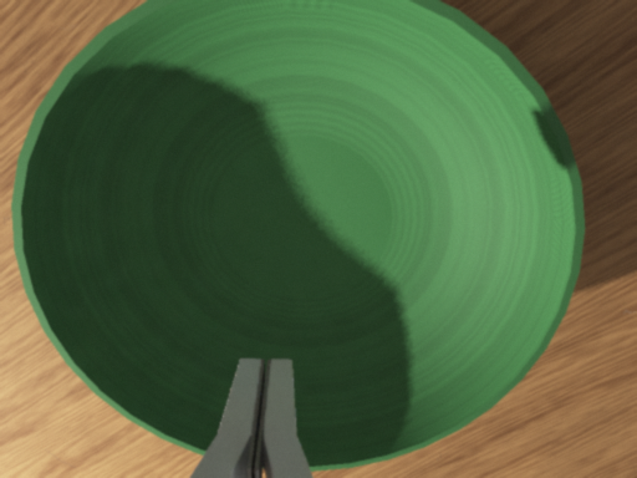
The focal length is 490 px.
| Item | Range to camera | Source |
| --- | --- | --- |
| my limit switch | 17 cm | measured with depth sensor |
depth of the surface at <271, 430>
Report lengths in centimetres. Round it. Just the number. 12
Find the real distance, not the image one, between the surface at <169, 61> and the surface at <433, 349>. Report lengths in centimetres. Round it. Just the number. 16
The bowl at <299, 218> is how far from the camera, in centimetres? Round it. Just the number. 21
